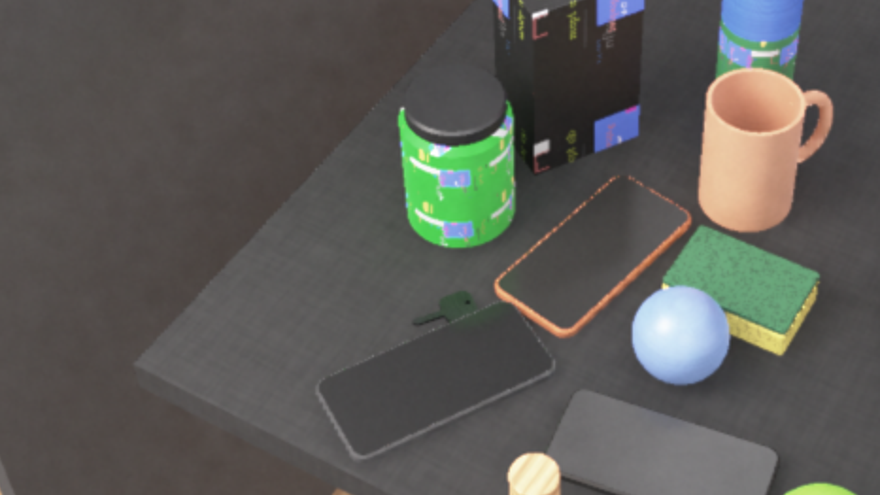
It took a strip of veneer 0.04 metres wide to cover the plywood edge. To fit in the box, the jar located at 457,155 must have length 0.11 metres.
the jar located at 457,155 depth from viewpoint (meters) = 1.14
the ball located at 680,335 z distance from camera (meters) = 1.07
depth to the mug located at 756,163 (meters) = 1.17
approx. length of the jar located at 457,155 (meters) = 0.14
